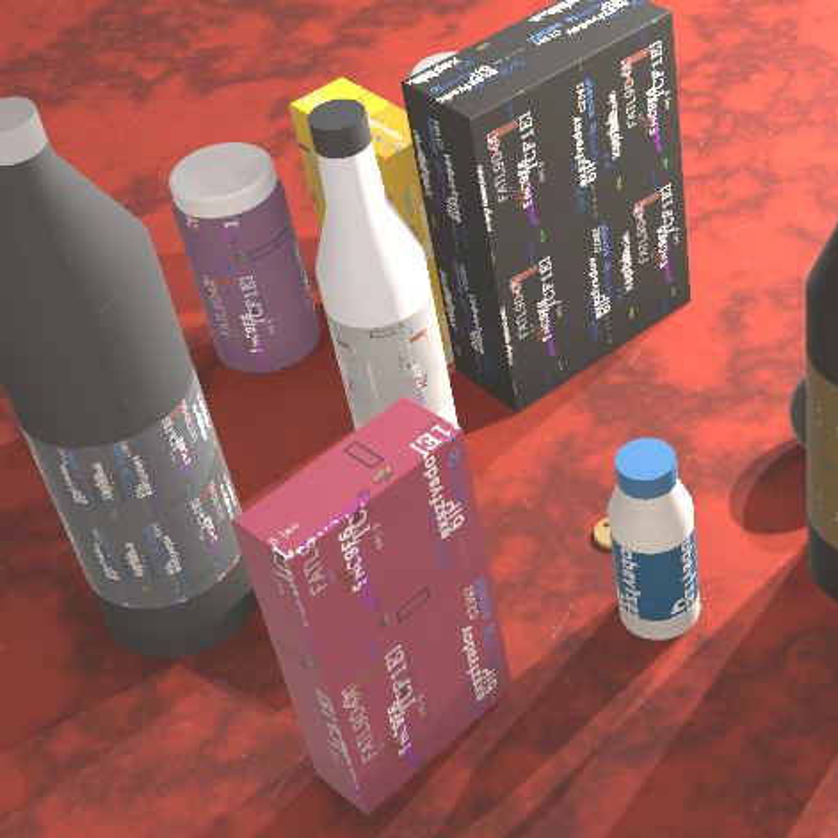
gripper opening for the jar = 6.6 cm
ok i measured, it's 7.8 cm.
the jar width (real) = 7.8 cm
